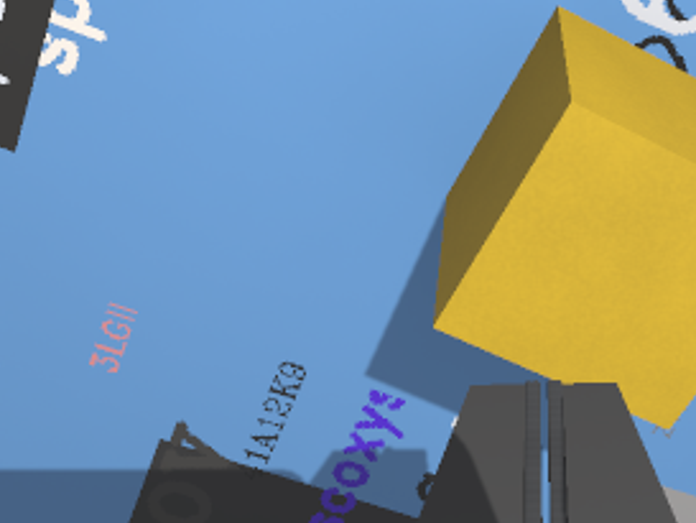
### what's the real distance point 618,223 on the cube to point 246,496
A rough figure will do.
around 12 cm

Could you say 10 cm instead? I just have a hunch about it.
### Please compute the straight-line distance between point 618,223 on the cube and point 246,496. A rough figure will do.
around 12 cm

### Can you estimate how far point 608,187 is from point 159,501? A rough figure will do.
around 13 cm

